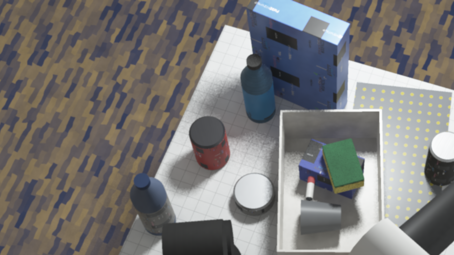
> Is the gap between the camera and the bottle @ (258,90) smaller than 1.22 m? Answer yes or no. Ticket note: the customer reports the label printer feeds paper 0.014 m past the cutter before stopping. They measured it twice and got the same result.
no
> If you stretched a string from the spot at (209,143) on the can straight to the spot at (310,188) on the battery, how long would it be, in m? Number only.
0.22
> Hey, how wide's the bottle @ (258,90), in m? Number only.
0.06
